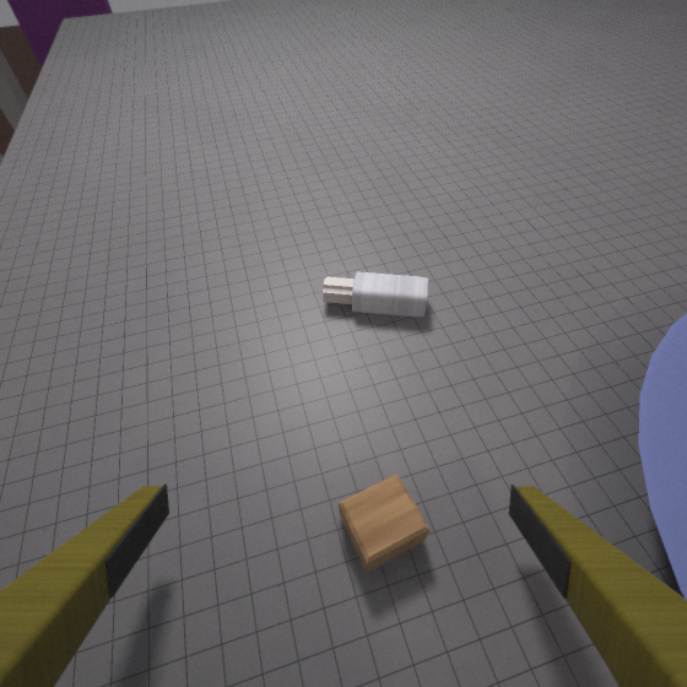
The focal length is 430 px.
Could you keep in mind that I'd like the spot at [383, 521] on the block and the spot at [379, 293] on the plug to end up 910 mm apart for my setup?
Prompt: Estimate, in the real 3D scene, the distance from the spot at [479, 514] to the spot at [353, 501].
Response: 47 mm.

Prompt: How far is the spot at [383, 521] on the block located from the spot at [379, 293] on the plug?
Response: 105 mm.

